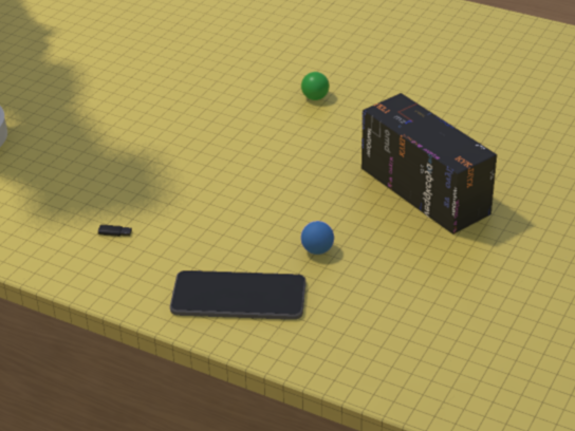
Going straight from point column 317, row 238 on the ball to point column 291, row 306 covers 0.1 m.
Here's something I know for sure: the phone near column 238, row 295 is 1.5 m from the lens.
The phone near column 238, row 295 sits 1.5 m from the camera.
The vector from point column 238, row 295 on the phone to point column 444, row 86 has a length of 0.5 m.
